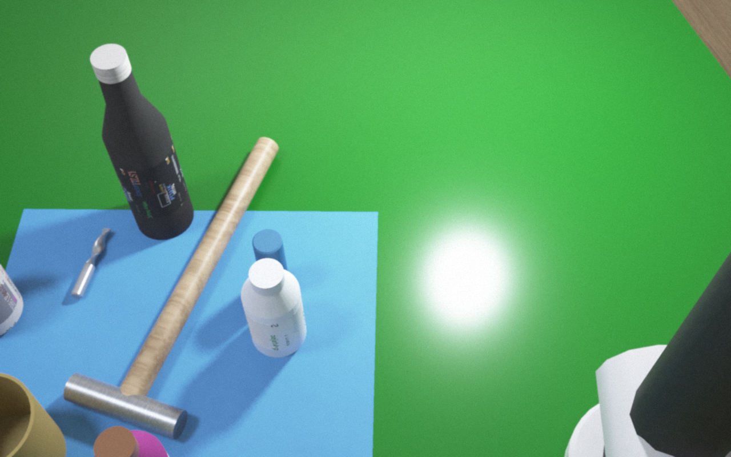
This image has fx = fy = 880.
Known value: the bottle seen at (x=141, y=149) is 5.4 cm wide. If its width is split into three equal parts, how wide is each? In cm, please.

1.8 cm

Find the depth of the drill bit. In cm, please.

82.4 cm

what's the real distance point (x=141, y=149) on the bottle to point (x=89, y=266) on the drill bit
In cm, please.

14.6 cm

